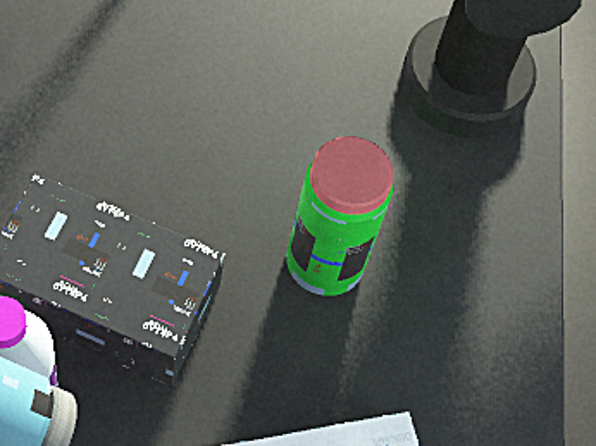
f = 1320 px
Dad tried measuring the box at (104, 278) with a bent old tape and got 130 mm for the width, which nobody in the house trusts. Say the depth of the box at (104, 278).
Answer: Roughly 980 mm from the viewpoint.
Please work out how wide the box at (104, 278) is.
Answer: Looks like 105 mm.
